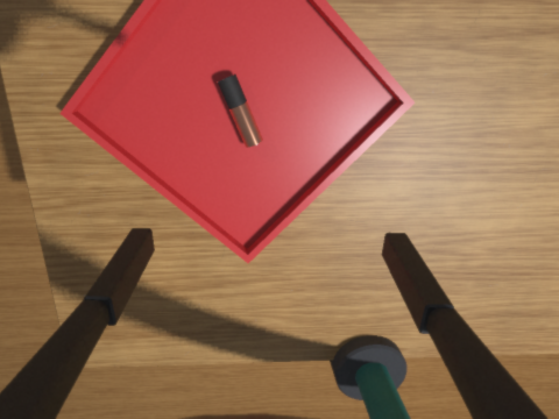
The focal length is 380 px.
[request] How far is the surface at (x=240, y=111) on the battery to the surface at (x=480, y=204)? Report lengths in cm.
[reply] 27.9
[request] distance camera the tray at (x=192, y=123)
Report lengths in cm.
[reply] 35.9
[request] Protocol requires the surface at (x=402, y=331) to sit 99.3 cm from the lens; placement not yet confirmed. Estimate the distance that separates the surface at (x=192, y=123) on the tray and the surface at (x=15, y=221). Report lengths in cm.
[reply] 99.4
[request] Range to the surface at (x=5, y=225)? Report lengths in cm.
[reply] 106.3
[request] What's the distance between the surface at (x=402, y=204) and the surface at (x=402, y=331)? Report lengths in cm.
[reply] 17
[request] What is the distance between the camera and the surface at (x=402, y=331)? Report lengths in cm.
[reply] 47.9
